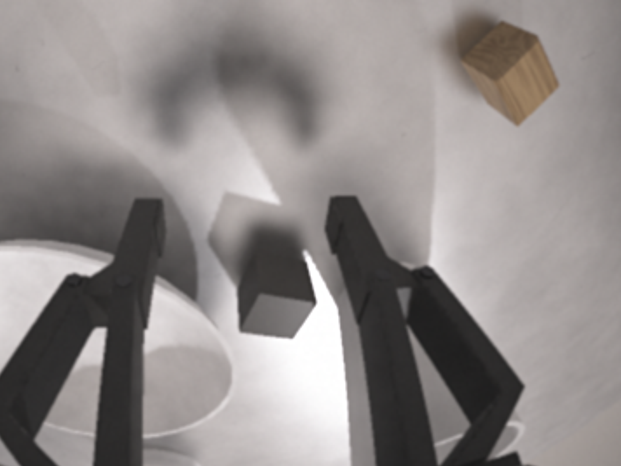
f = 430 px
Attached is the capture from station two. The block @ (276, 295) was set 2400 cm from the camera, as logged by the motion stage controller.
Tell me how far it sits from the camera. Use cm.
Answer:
Roughly 19.6 cm. The 2400 cm figure must have the wrong number or unit.
